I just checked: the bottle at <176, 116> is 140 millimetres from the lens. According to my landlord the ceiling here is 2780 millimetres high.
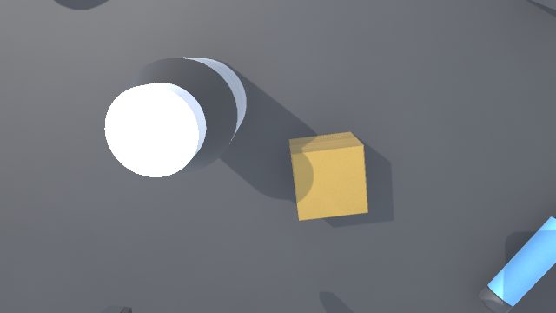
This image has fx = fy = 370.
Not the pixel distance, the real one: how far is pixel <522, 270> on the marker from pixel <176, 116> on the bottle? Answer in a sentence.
It comes to 275 millimetres.

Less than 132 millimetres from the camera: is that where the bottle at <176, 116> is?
no

